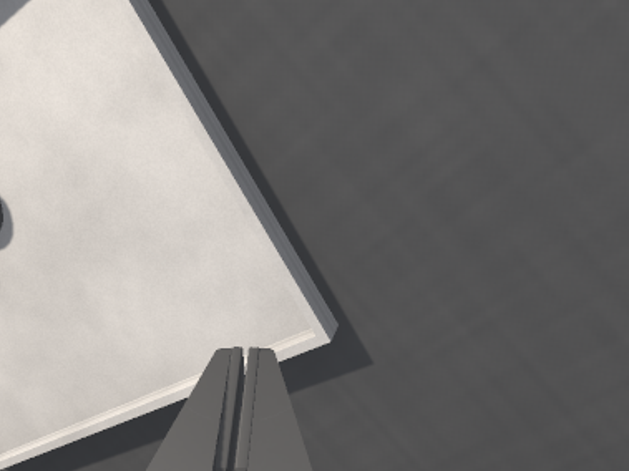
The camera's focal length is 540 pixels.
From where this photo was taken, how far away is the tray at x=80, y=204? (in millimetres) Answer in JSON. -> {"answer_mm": 181}
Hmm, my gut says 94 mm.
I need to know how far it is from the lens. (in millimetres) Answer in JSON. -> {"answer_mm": 181}
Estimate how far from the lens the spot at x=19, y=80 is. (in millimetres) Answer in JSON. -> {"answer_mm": 171}
